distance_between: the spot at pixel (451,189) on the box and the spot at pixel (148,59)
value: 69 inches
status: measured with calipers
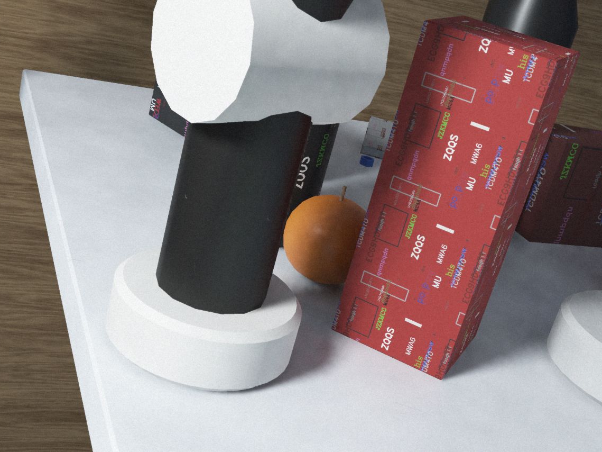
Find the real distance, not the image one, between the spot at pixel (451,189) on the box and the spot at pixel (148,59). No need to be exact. Straight line: 69 inches.
